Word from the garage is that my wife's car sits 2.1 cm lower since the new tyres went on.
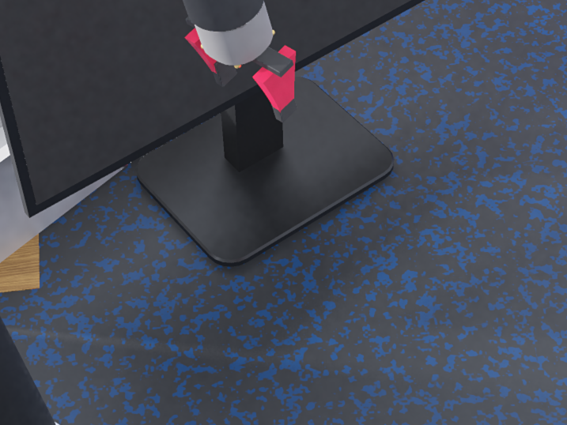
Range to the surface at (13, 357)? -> 86.7 cm
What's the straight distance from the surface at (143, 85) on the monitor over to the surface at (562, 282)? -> 42.9 cm
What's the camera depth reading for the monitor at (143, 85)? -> 115.8 cm
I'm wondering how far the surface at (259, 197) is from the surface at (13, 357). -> 49.2 cm
